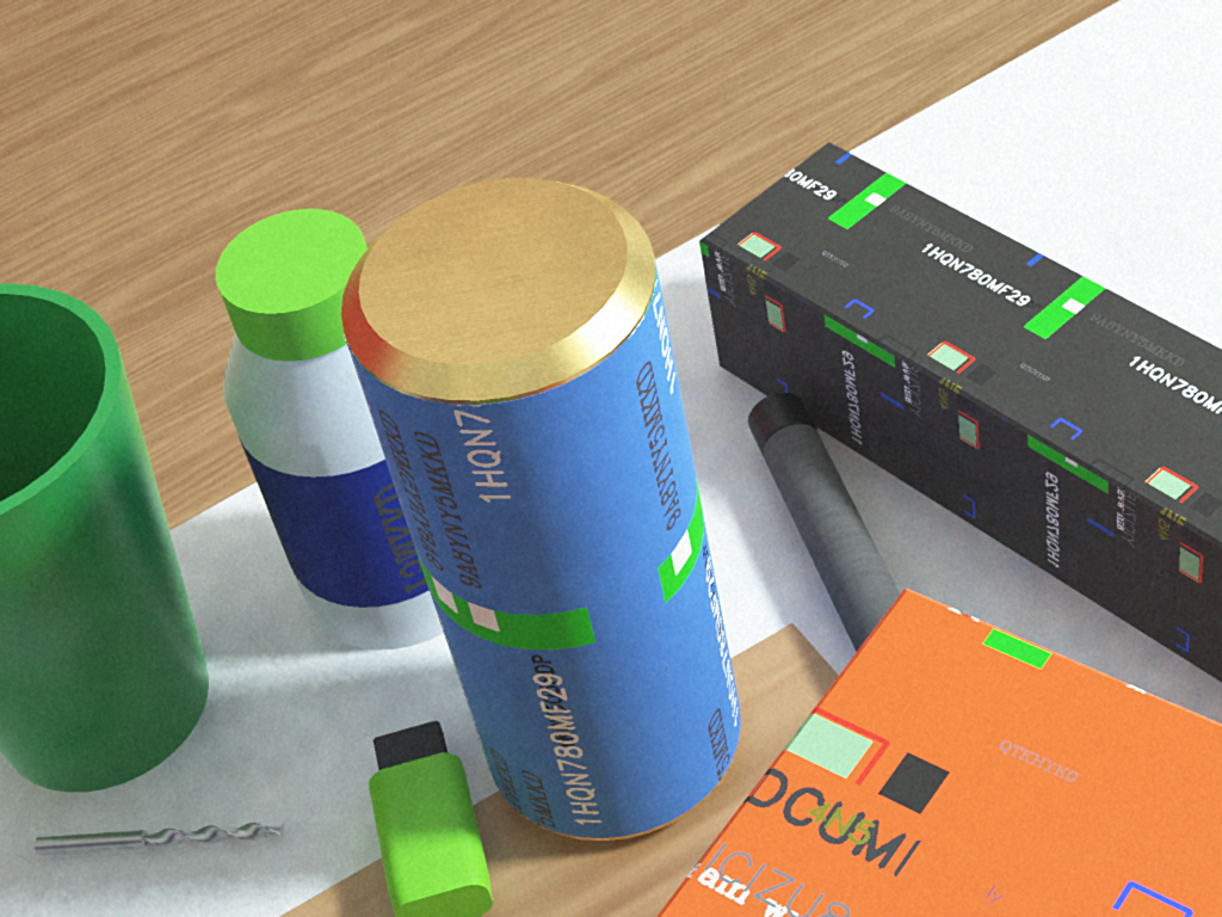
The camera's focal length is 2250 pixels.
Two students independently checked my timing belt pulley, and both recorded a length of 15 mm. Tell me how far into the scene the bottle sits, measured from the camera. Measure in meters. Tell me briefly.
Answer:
The depth at the bottle is 0.447 m.
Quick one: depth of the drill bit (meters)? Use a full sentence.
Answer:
In camera coordinates, the drill bit has a depth of 0.467 m.
